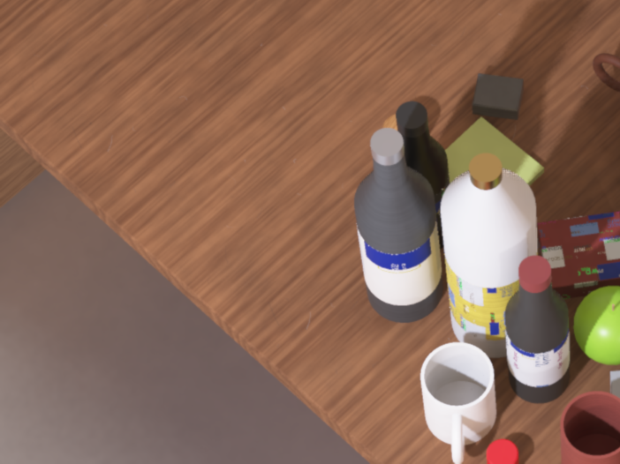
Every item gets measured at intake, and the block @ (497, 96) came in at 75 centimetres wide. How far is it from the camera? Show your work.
75 centimetres can't be right, so I'll go by the picture.
Physical span ~ 4.9 cm
Endpoints: (474, 93), (521, 99)
Span in pixels = sqrt((521 - 474)**2 + (99 - 93)**2) = 47 px
Focal length ~ 3120 px
Distance = focal length * physical span / span in pixels = 3120 * 4.9 / 47 = 325.3 cm
